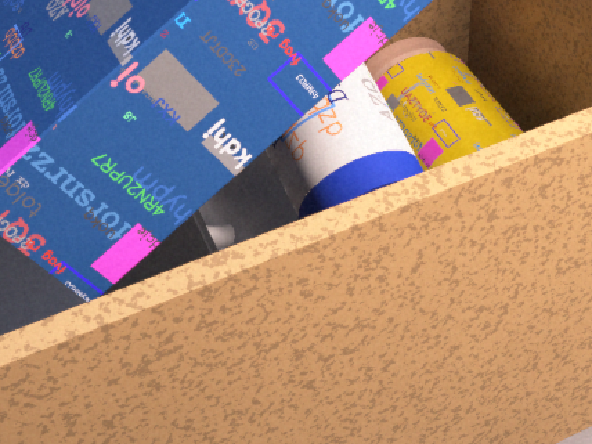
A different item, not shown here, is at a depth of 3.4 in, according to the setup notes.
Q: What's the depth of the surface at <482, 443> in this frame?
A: about 21.5 in
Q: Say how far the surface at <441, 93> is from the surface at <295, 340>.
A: about 10.2 in
